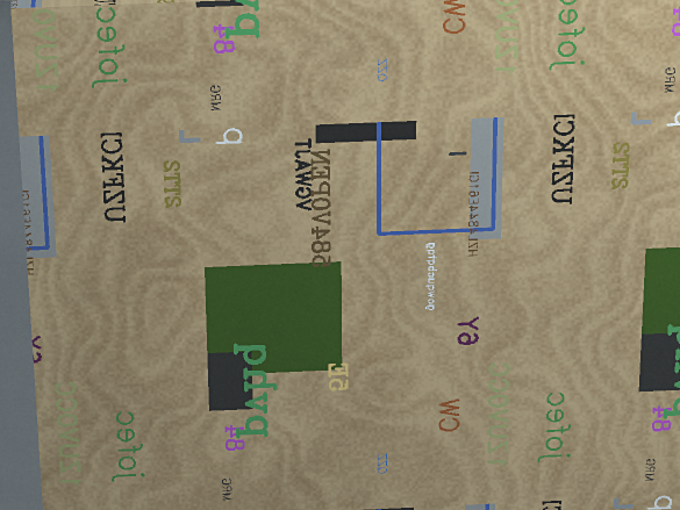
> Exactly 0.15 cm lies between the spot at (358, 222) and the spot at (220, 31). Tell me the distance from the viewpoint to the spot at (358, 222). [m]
~1.72 m
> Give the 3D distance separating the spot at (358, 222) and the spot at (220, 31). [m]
I think there's been a mix-up: it looks like 0.15 m, not 0.15 cm.
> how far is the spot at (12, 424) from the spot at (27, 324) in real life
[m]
~0.27 m
